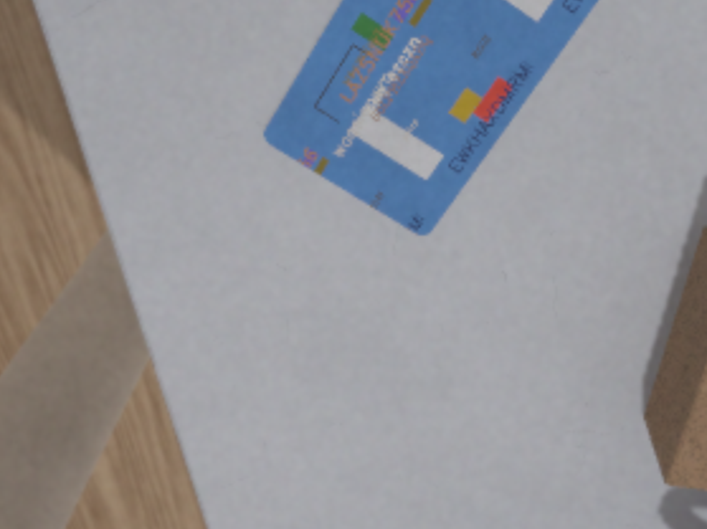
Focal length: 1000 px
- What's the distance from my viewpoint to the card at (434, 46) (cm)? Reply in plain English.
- The card at (434, 46) is at a depth of 26.2 centimeters.
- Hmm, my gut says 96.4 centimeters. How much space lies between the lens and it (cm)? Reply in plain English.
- Relative to the camera, the card at (434, 46) sits at a depth of 26.2 centimeters.
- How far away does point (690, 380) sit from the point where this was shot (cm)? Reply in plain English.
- The camera sees point (690, 380) at a depth of 26.7 centimeters.
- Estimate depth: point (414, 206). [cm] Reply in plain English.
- Along the camera's viewing axis, point (414, 206) is 28.1 centimeters out.
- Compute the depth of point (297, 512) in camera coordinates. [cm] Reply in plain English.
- Seen from the camera, point (297, 512) lies at a depth of 33.2 centimeters.
